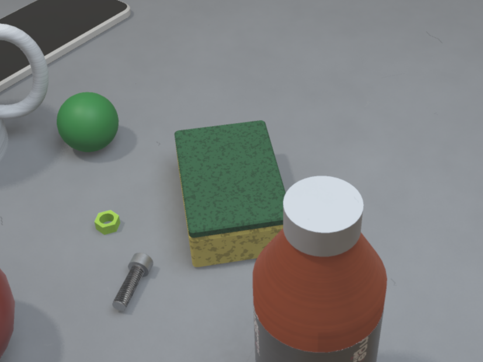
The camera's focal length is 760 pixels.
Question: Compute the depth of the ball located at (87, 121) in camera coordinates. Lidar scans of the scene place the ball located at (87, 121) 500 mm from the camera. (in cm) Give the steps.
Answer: Depth ≈ 50.0 cm, as given
No estimate is needed, so the answer is 50.0 cm.
